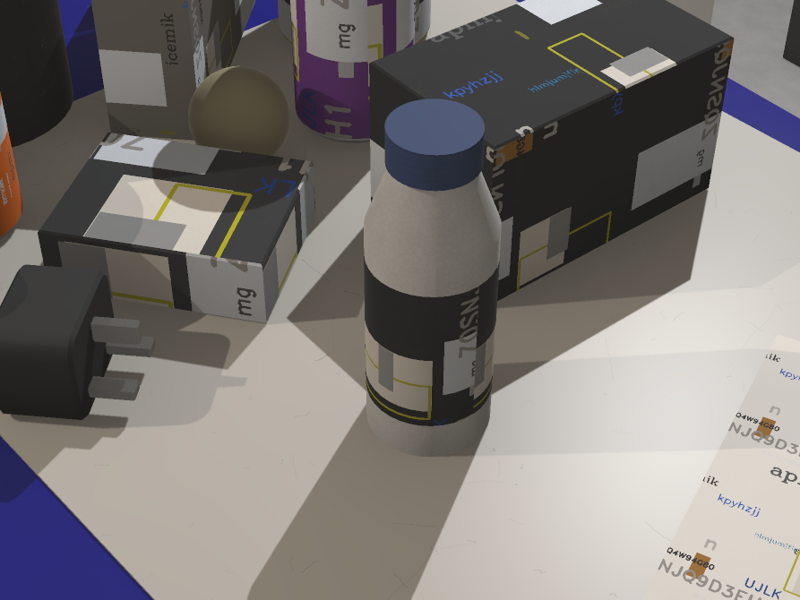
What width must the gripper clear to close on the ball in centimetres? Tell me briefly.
Somewhere near 4.1 centimeters.
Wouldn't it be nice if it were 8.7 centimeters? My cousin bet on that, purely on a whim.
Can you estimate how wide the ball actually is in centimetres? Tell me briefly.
Around 4.1 centimeters across.
